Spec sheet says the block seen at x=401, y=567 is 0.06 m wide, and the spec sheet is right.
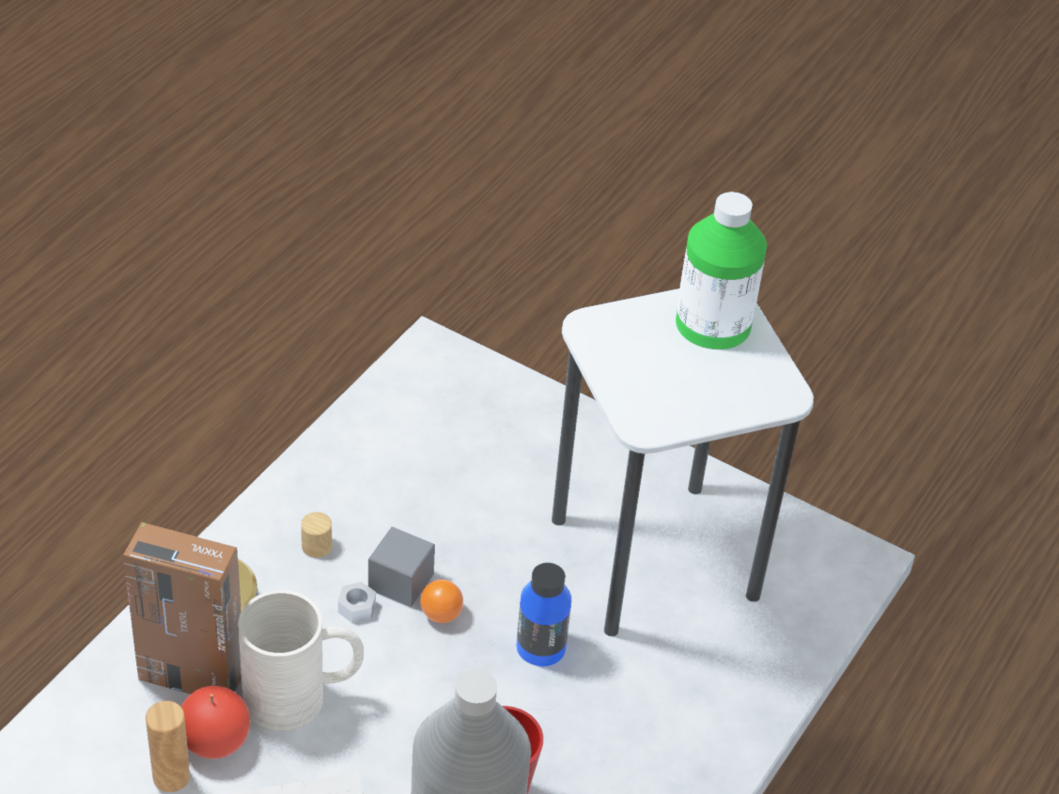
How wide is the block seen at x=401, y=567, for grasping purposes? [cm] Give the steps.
Actual size = 6.0 cm (as stated)
No estimate is needed, so the answer is 6.0 cm.
